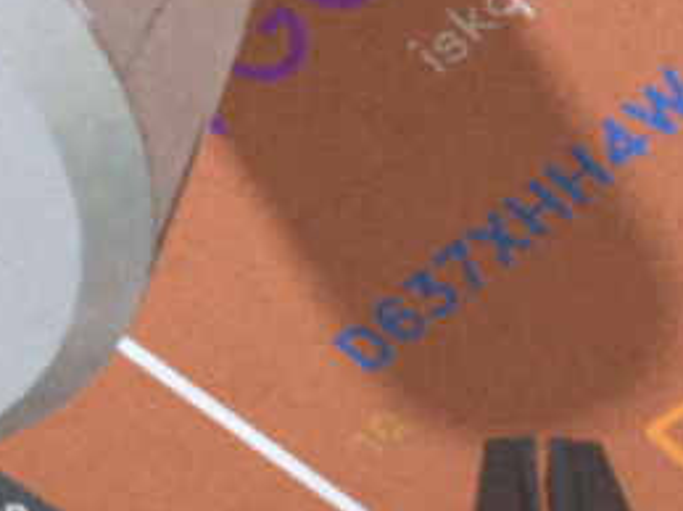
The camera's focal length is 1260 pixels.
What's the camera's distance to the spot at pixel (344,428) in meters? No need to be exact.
0.27
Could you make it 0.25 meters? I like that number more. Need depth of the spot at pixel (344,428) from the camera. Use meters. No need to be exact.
0.27
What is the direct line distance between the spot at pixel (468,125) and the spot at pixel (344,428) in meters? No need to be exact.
0.08
